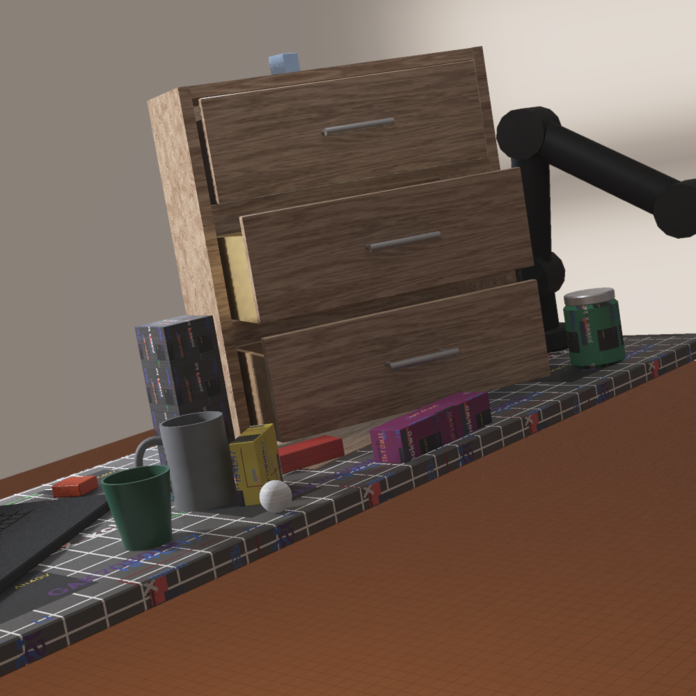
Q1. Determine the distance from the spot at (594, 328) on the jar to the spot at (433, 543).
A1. 2.4 m.

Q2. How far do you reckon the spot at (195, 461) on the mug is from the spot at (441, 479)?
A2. 3.6 m.

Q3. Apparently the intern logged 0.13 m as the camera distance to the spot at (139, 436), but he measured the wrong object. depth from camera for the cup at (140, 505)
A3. 1.32 m.

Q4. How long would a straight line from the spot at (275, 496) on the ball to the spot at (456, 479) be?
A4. 3.61 m.

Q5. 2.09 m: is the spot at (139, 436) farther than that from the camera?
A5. Yes.

